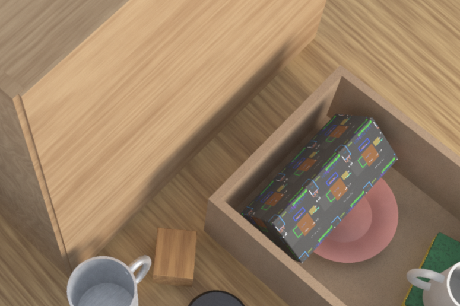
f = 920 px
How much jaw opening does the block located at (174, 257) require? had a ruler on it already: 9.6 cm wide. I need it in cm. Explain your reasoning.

Real size = 9.6 cm (from the question)
So the width is 9.6 cm.
